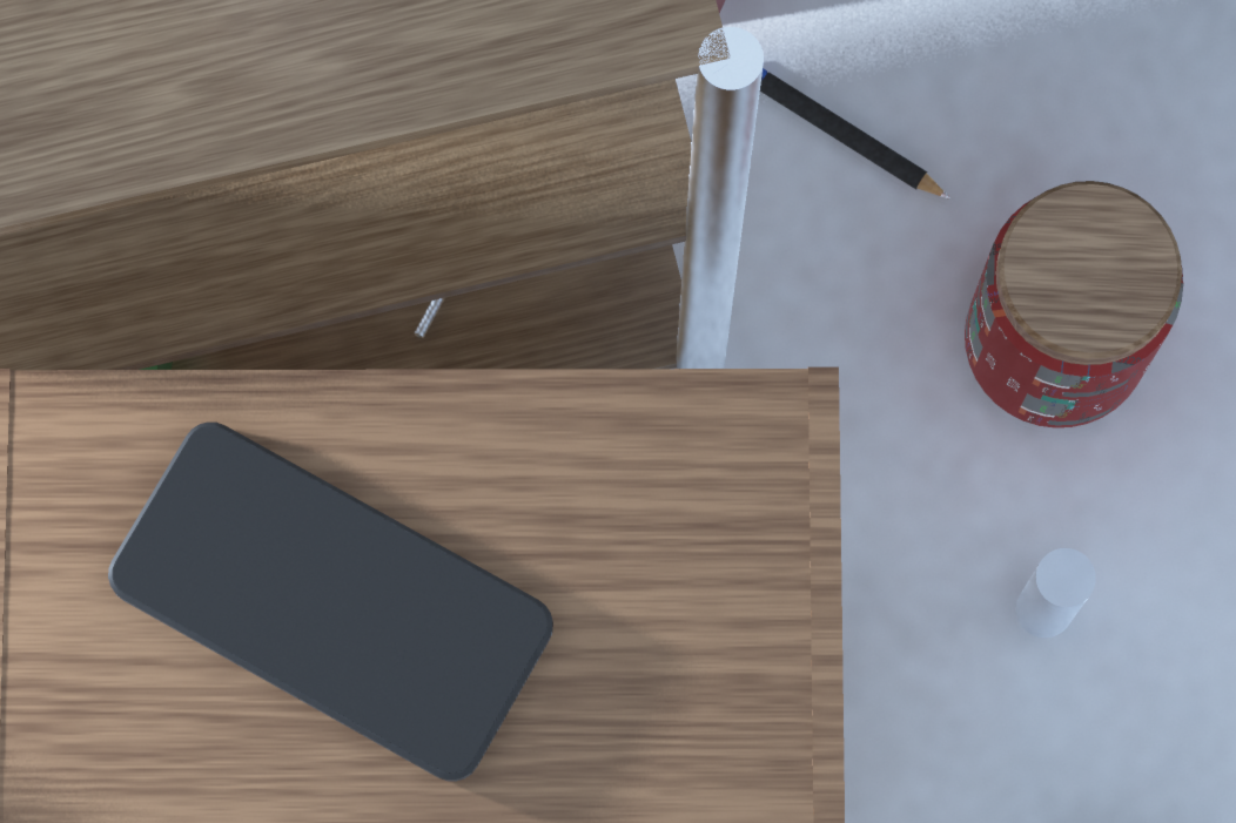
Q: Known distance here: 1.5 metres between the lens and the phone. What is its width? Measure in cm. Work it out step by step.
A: Distance = 150.0 cm (as stated)
Endpoints: (281, 688), (380, 512)
Size in pixels = sqrt((380 - 281)^2 + (688 - 512)^2) = 202 px
Focal length ≈ 3990 px
Actual size = distance * size in pixels / focal length = 150.0 * 202 / 3990 = 7.6 cm
